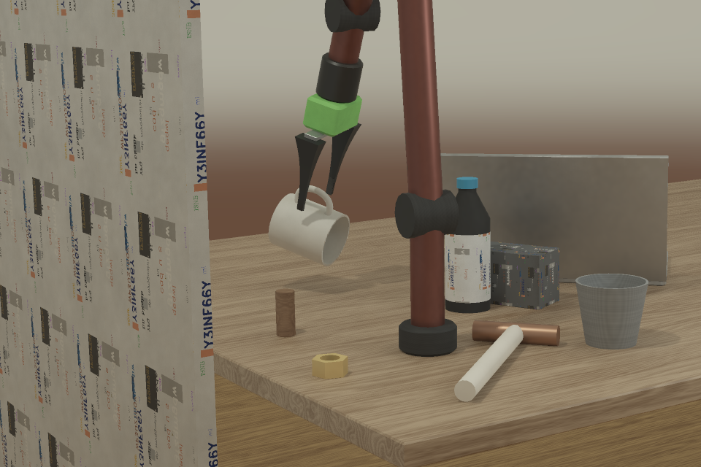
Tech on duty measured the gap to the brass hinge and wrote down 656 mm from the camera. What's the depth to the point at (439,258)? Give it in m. 1.72 m
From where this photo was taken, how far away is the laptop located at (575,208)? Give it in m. 2.06 m
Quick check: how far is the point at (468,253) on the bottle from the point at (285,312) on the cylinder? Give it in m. 0.28 m
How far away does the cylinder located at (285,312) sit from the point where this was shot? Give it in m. 1.83 m
